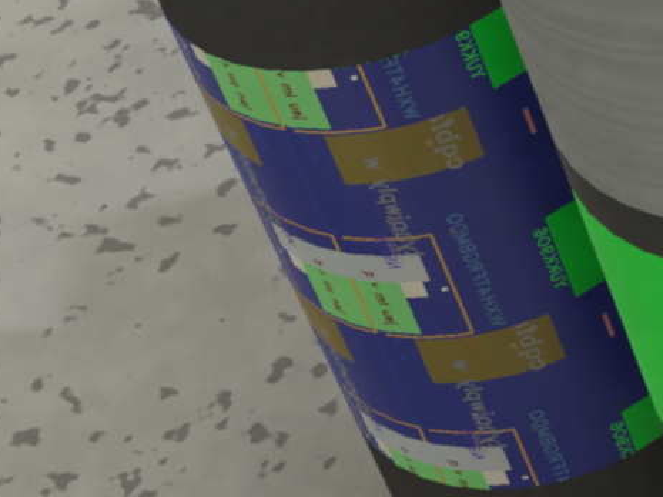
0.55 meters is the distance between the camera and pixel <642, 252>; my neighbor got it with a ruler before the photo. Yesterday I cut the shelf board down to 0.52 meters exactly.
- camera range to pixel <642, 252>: 0.55 meters.
